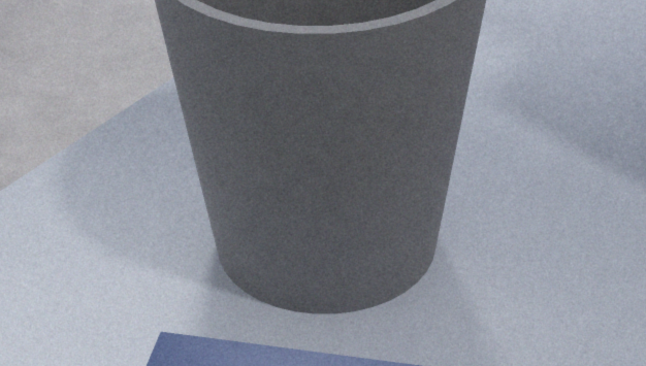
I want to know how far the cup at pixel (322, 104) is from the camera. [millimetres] 368
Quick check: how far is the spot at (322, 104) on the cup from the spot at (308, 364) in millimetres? 61
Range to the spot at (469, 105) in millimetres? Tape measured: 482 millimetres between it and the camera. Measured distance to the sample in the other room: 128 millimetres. 482
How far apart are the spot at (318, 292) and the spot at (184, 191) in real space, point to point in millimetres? 61
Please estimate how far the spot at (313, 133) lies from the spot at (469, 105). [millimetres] 116
